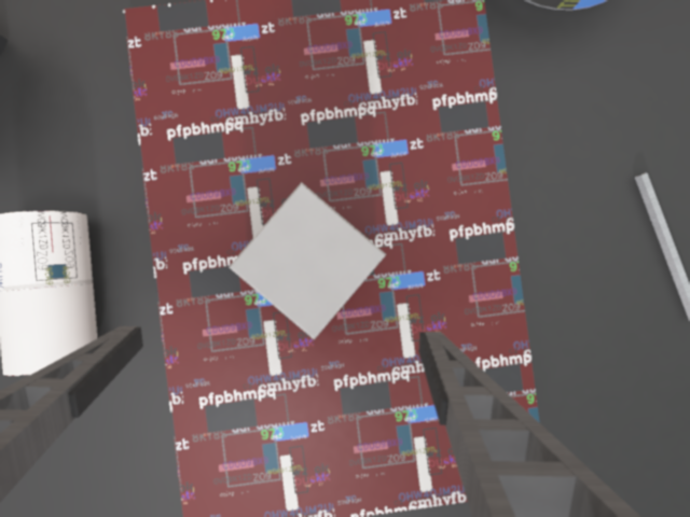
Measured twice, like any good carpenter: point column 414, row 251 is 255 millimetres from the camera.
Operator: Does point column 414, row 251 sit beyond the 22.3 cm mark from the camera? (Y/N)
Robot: Y
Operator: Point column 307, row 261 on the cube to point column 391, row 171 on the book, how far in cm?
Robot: 8.2
